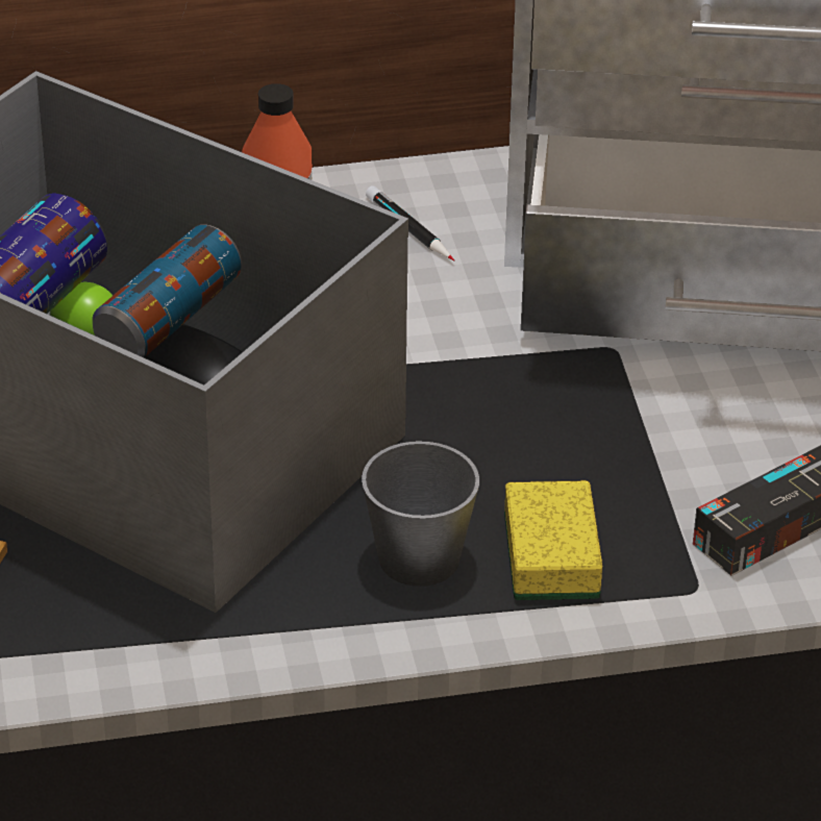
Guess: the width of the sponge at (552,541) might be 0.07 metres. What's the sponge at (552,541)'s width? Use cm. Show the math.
Depth: about 205.2 cm
Opposite edges: (507, 542), (597, 539)
Size in the image = sqrt((597 - 507)^2 + (542 - 539)^2) = 90 px
Focal length: about 2660 px
Real size = depth * size in the image / focal length = 205.2 * 90 / 2660 = 6.9 cm
